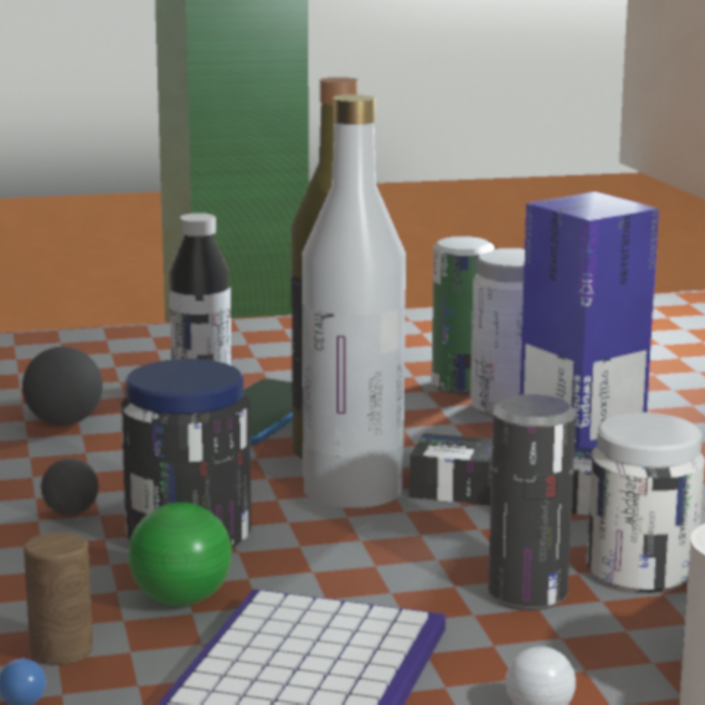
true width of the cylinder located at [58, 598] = 38 mm
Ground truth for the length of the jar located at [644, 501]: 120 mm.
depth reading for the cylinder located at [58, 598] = 1013 mm
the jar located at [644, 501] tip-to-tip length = 120 mm
